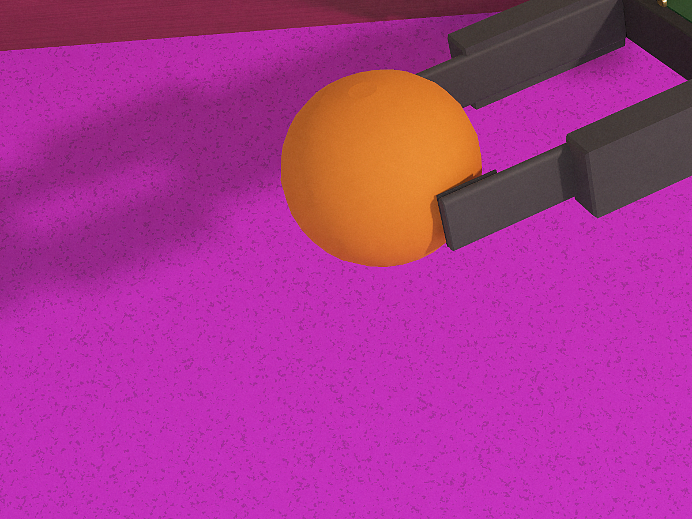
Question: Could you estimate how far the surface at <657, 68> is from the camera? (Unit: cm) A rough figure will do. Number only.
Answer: 87

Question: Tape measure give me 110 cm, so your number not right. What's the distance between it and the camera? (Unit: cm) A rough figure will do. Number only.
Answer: 110

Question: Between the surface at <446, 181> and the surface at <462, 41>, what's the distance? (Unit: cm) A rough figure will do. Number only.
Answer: 11

